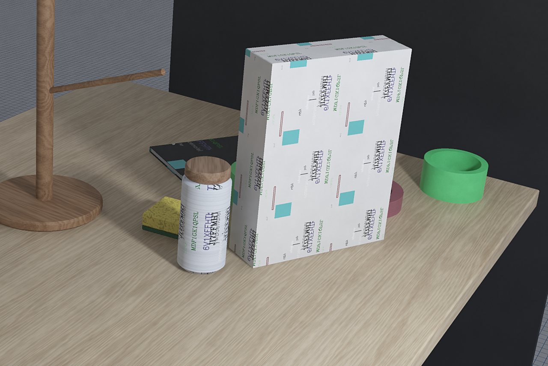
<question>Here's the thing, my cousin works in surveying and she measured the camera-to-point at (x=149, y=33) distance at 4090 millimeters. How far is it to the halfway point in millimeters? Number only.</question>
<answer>2045</answer>
